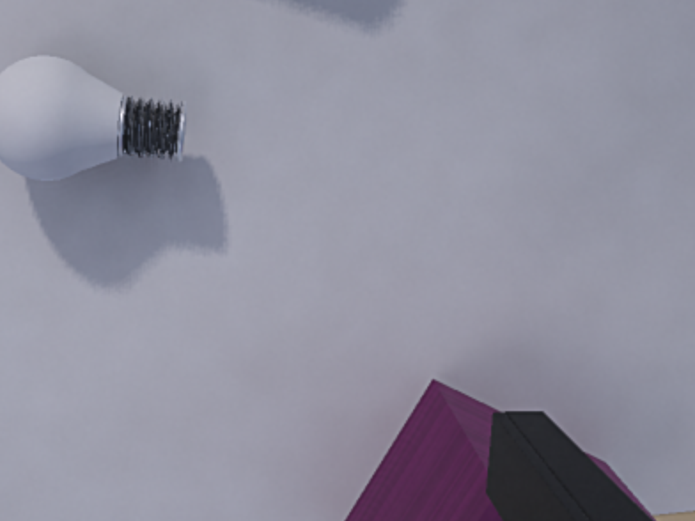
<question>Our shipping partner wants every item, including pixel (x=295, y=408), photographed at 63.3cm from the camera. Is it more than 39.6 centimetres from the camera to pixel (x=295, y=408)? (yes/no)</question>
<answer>No.</answer>
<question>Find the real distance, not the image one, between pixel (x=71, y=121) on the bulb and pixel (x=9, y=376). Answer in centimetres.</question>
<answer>6.5</answer>
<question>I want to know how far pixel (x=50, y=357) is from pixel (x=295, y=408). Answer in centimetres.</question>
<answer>5.5</answer>
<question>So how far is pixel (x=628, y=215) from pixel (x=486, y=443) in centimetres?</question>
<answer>5.7</answer>
